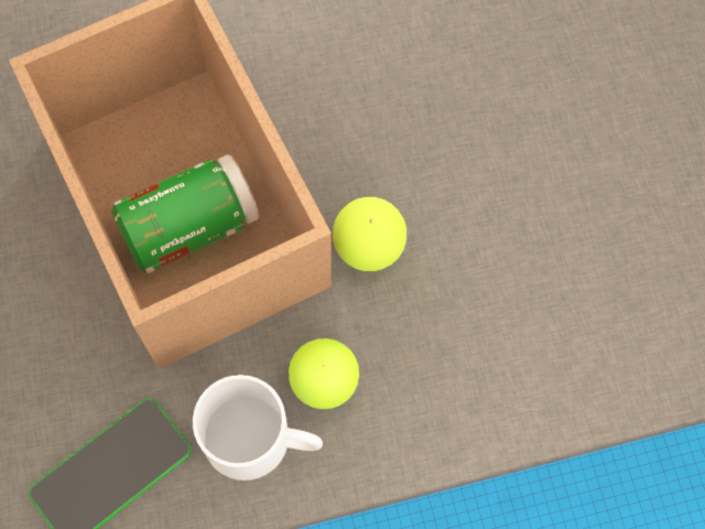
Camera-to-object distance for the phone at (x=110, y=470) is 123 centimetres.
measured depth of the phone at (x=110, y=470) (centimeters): 123
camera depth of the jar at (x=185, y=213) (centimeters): 123.9
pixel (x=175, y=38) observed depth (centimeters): 128
